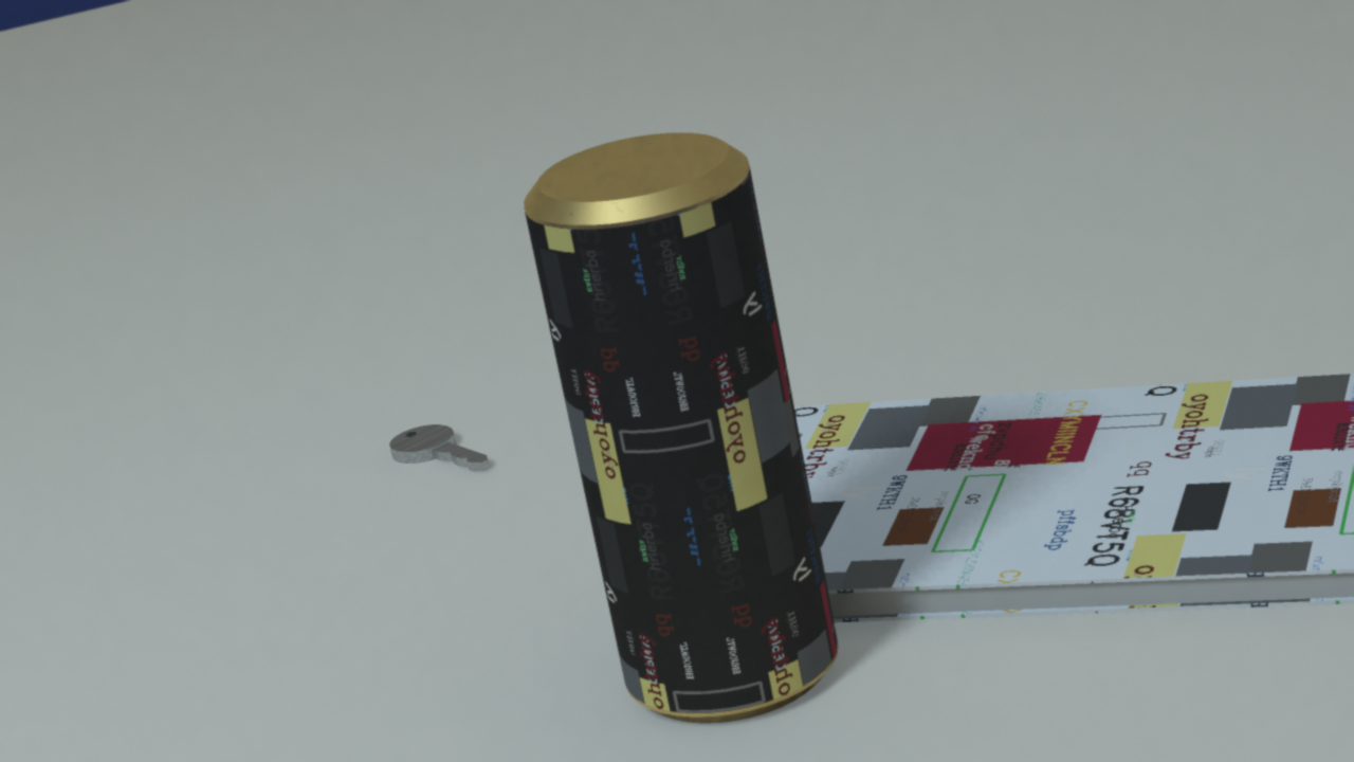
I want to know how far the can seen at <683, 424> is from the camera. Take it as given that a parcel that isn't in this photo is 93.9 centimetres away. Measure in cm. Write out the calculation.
Physical size ≈ 5.2 cm
Opposite edges: (575, 450), (793, 407)
Size in the image = √((793 - 575)² + (450 - 407)²) = 222 px
Focal length ≈ 3260 px
Depth = focal length × physical size / size in the image = 3260 × 5.2 / 222 = 76.4 cm
